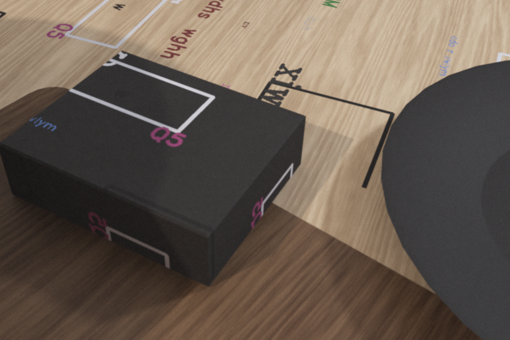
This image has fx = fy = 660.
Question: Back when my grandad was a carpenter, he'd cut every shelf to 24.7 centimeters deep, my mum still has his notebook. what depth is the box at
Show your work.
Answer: Real size ≈ 9.2 cm
Edges: (50, 104), (268, 206)
Apparent size = sqrt((268 - 50)^2 + (206 - 104)^2) = 241 px
Distance = focal length * real size / apparent size = 660 * 9.2 / 241 = 25.2 cm
